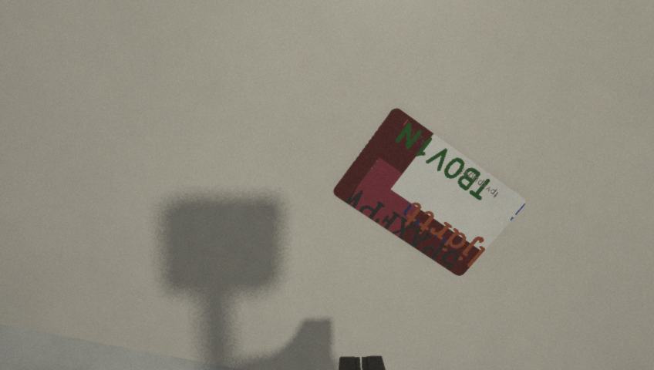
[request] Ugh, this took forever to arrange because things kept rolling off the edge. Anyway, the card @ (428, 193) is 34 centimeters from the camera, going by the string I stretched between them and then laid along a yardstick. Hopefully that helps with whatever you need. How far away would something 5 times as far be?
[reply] That would be 170 centimeters.
